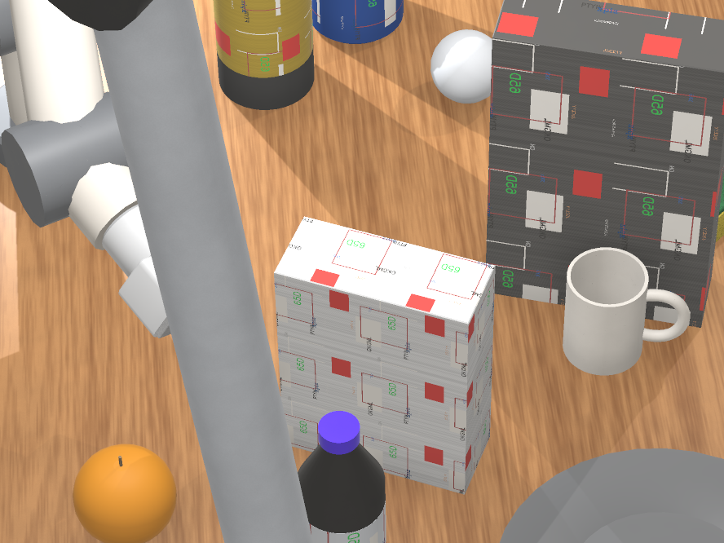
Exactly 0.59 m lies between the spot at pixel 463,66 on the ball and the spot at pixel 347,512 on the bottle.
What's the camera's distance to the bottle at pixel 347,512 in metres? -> roughly 1.97 m
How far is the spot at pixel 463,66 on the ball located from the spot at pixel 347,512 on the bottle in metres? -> 0.59 m
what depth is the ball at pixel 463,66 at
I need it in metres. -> roughly 2.43 m
